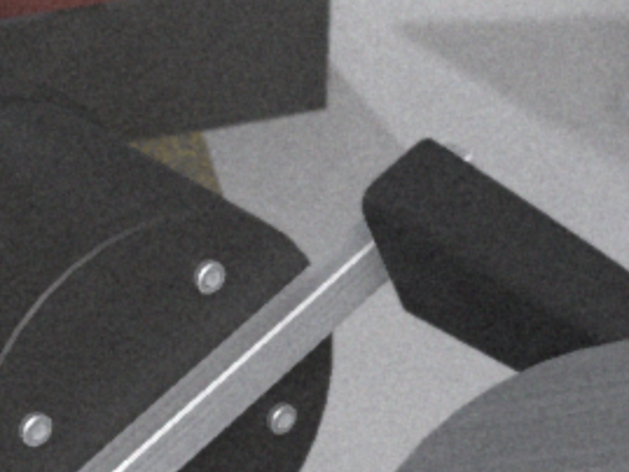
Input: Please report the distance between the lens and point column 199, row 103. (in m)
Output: 1.034
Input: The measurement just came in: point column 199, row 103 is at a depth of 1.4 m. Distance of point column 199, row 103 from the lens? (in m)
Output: 1.4
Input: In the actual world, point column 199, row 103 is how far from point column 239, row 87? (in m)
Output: 0.029
